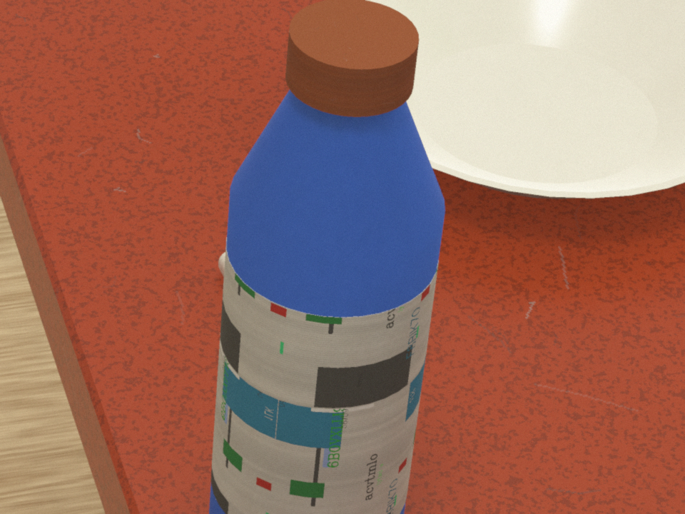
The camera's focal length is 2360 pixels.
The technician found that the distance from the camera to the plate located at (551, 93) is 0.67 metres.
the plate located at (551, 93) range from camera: 0.67 metres
